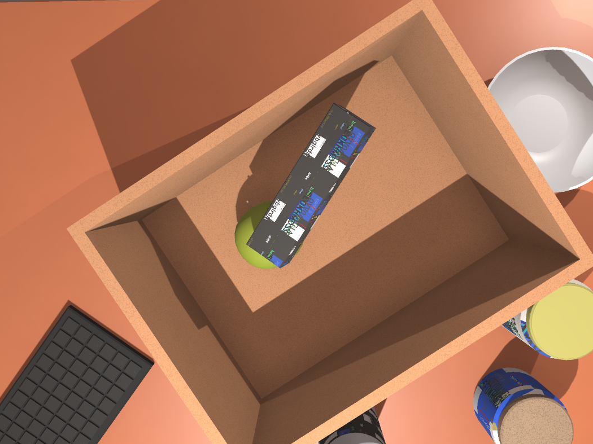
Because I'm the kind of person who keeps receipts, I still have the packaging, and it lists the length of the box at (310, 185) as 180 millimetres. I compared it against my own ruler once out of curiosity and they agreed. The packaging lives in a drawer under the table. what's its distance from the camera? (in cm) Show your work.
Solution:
Actual size ≈ 18.0 cm (your figure)
Edge pixels: (263, 257), (355, 114)
Apparent size = √((355 - 263)² + (257 - 114)²) = 170 px
Focal length ≈ 660 px
Depth = focal length × actual size / apparent size = 660 × 18.0 / 170 = 69.9 cm
